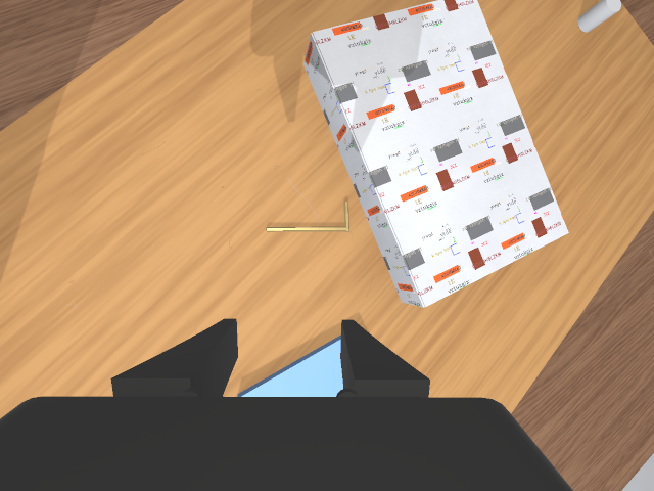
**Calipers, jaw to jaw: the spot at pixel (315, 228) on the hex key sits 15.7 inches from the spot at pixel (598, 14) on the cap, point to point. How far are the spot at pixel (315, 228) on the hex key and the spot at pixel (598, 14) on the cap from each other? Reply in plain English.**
The straight-line distance between the spot at pixel (315, 228) on the hex key and the spot at pixel (598, 14) on the cap is 15.7 inches.

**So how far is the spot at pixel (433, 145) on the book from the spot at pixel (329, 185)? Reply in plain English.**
The 3D distance between the spot at pixel (433, 145) on the book and the spot at pixel (329, 185) comes to 3.8 inches.

